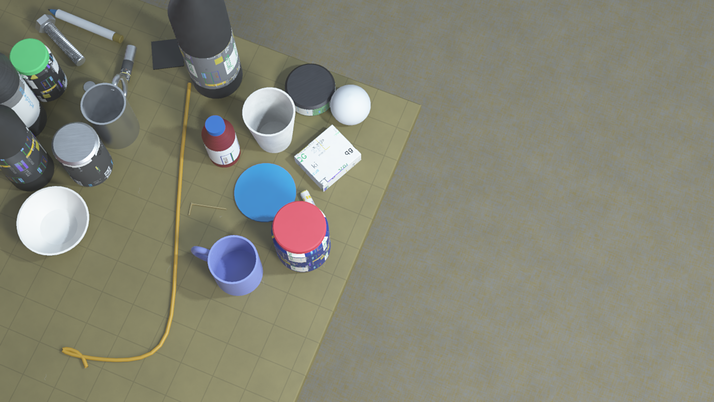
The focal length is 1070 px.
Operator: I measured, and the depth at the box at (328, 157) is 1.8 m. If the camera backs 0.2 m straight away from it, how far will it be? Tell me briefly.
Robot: It works out to 2 m.
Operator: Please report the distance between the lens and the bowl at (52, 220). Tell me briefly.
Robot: Depth: 1.8 m.
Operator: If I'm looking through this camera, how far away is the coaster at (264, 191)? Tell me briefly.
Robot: 1.81 m from the camera.
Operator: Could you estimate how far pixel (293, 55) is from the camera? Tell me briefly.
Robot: The camera is 2.62 m from pixel (293, 55).
